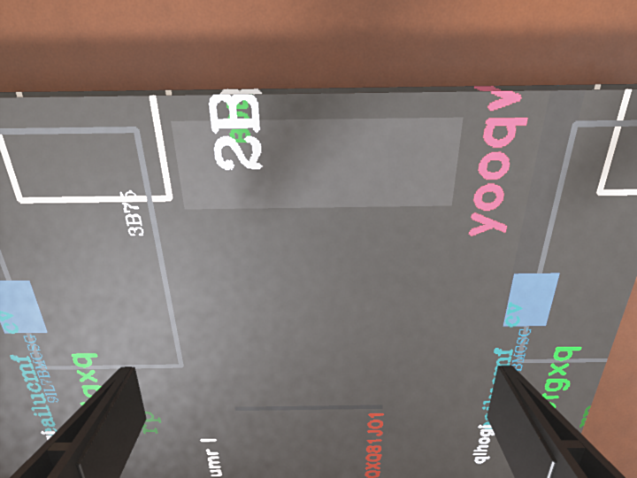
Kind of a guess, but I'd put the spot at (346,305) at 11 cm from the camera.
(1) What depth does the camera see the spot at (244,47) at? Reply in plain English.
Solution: Relative to the camera, the spot at (244,47) sits at a depth of 12 cm.
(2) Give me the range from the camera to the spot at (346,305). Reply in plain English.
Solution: In camera coordinates, the spot at (346,305) has a depth of 14 cm.
